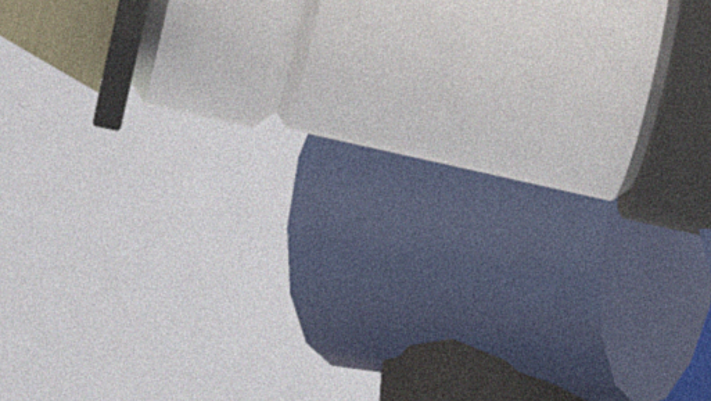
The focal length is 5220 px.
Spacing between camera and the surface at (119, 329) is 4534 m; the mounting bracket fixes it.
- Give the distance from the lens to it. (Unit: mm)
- I think there's been a mix-up: it looks like 4534 mm, not 4534 m.
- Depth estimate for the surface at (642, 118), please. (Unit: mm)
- roughly 1107 mm
